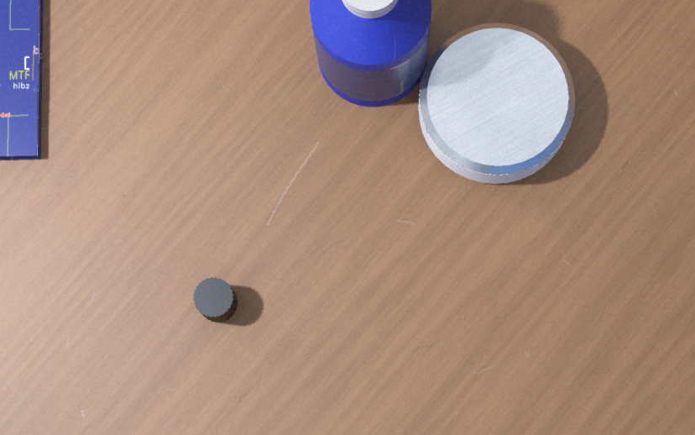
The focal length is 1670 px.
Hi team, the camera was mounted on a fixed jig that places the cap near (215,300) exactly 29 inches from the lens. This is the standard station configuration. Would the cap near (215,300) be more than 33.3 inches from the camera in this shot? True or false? False.
